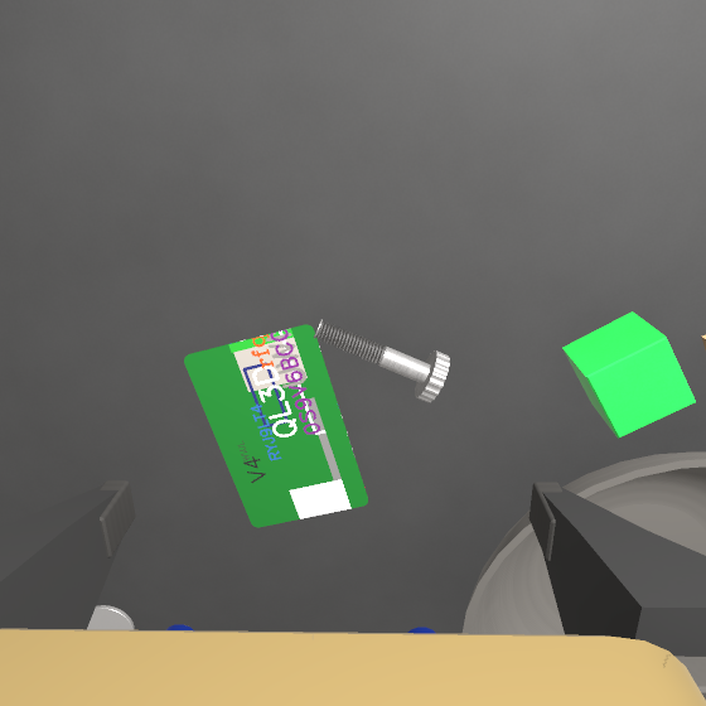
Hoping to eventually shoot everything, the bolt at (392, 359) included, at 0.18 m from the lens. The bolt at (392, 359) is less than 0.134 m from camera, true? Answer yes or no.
no

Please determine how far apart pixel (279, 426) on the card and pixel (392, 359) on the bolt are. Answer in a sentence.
They're about 0.059 m apart.

